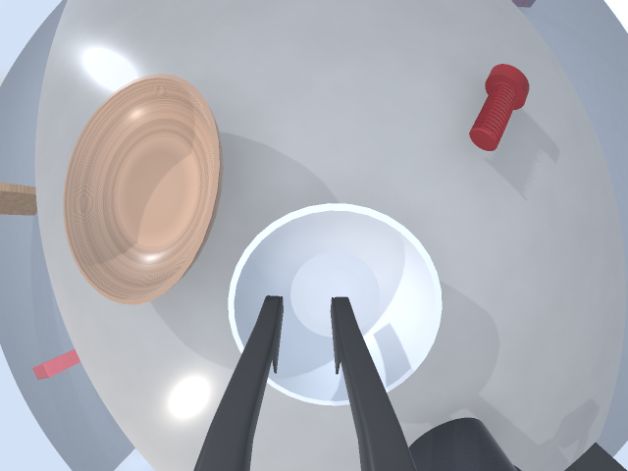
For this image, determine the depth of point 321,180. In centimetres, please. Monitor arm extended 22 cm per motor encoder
14.5
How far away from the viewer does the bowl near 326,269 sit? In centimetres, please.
14.1
